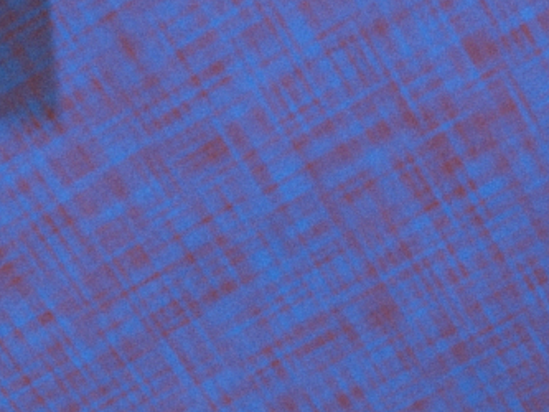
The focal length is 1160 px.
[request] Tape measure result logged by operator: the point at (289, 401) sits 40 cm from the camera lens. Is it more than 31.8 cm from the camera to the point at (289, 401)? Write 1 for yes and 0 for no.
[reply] 1
